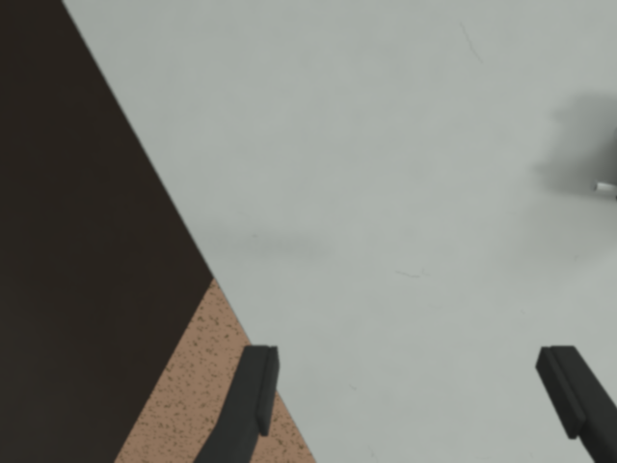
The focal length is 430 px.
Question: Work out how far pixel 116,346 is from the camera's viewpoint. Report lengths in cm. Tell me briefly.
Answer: Maybe 58.9 centimeters.

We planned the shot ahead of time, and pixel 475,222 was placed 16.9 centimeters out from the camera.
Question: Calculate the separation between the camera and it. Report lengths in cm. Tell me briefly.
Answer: The depth is 16.9 centimeters.

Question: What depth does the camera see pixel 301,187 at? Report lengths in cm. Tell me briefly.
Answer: 17.1 centimeters.

